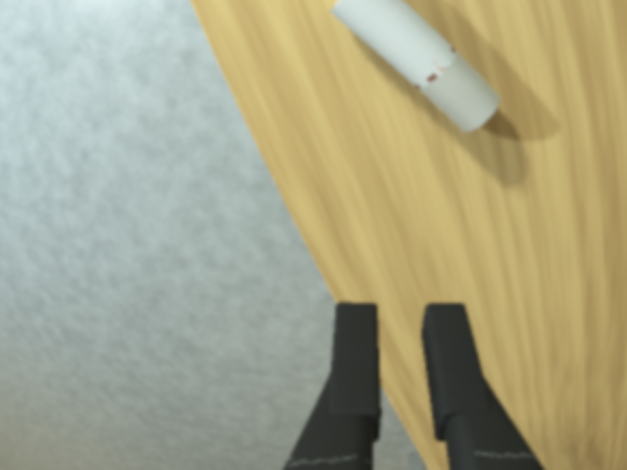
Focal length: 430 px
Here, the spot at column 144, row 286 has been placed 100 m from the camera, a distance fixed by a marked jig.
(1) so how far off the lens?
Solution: It looks closer to 1.41 m, so I'd double-check that 100 m.
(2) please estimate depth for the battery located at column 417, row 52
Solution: approximately 0.14 m
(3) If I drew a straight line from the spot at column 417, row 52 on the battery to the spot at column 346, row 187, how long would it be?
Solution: approximately 0.07 m
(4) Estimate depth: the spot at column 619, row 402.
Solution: approximately 0.27 m
